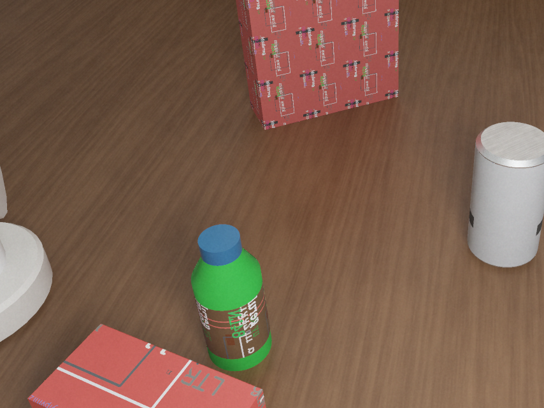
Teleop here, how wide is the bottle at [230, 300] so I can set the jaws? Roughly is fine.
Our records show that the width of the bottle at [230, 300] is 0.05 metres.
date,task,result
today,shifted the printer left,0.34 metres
0.05 metres
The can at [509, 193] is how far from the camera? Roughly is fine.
0.58 metres
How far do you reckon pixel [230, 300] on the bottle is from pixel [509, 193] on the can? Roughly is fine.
0.25 metres
